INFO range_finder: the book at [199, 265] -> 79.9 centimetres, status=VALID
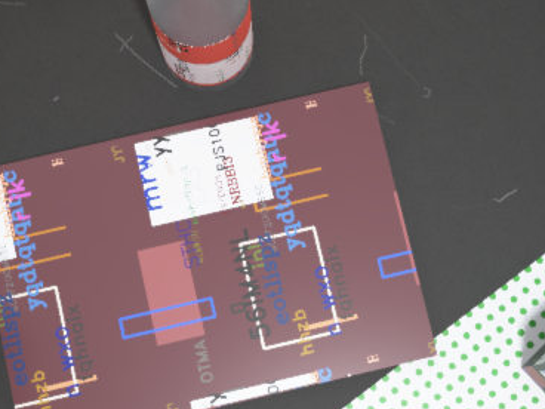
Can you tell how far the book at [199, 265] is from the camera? 79.9 centimetres.
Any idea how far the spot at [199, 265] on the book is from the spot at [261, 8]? 16 centimetres.
